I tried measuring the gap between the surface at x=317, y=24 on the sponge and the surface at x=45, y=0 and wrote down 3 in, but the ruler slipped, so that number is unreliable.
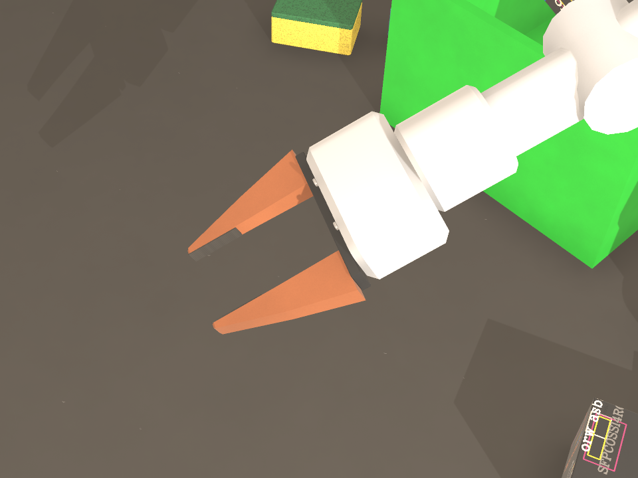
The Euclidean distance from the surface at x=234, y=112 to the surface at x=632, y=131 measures 15.6 in.
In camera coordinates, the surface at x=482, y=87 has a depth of 31.4 in.
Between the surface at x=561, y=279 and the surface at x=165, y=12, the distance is 20.8 in.
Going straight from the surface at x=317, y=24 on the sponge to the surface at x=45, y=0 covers 12.4 in.
